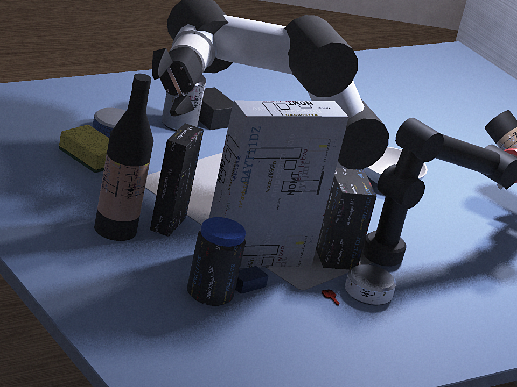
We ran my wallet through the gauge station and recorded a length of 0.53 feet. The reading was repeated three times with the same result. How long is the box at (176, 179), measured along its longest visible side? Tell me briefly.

It measures roughly 0.7 feet.

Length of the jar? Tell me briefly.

I make the jar about 0.5 feet.

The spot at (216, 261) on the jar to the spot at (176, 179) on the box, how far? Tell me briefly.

It's about 0.7 feet.

